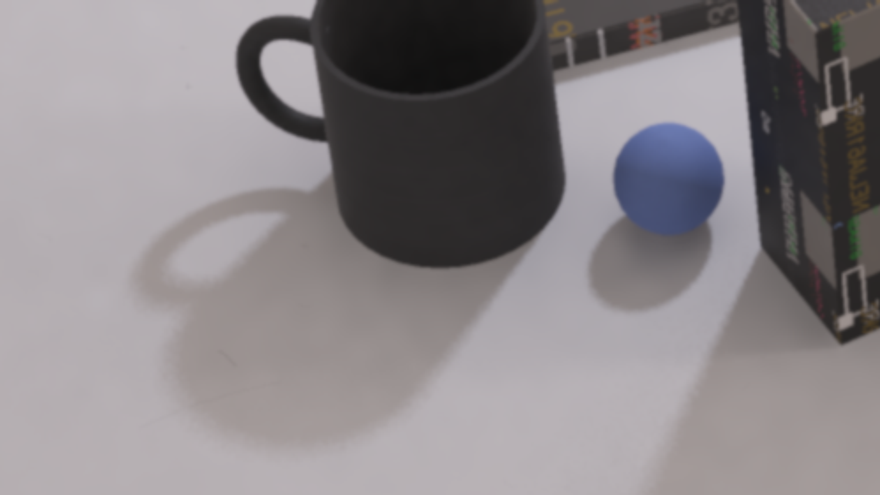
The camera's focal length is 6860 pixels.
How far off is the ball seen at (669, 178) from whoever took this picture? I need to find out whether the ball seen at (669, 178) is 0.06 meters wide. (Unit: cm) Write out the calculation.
Actual size ≈ 4.2 cm
Endpoints: (612, 178), (723, 178)
Size in the image = 723 - 612 = 111 px
Distance from the camera = focal length * actual size / size in the image = 6860 * 4.2 / 111 = 259.6 cm
